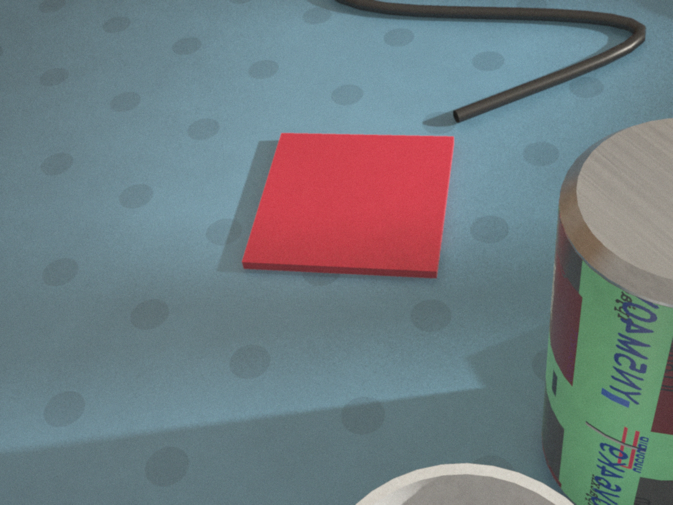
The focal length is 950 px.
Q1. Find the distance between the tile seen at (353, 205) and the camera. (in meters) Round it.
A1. Around 0.41 m.

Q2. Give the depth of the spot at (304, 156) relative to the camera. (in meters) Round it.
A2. About 0.44 m.

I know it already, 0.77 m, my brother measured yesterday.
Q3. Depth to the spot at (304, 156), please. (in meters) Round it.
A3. The camera is 0.77 m from the spot at (304, 156).

